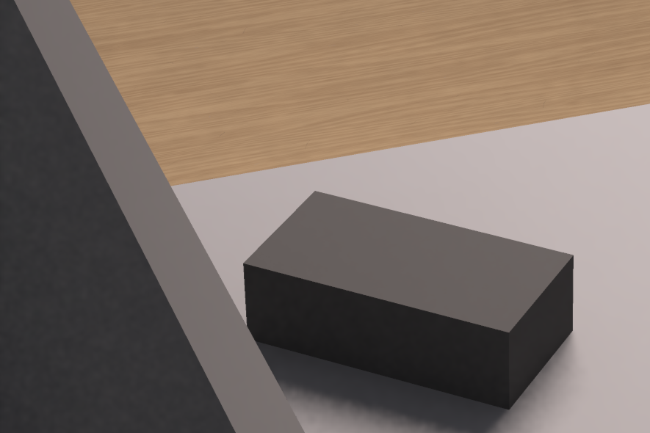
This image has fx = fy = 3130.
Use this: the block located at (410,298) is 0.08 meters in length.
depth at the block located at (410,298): 0.746 meters
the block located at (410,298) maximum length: 0.08 meters
